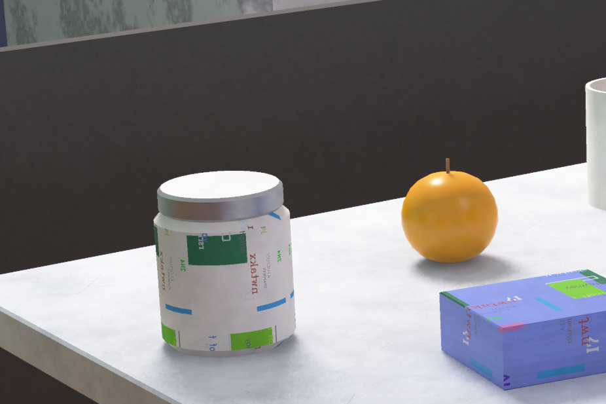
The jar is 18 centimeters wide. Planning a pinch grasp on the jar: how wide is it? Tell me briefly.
The physical width of the jar comes out to 18 centimeters.

